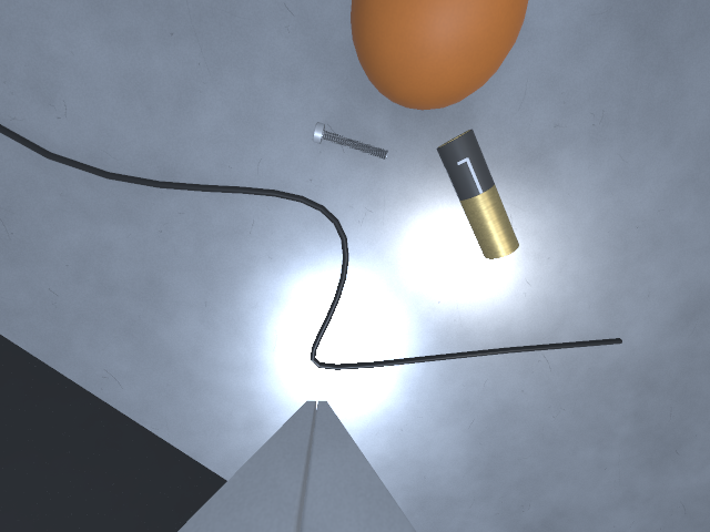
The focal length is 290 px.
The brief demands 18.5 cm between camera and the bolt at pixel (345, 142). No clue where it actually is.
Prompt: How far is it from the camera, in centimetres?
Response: approx. 14.4 cm

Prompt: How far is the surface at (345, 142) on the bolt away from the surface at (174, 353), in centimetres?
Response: approx. 15.4 cm

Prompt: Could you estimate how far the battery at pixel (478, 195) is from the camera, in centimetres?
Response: approx. 14.3 cm

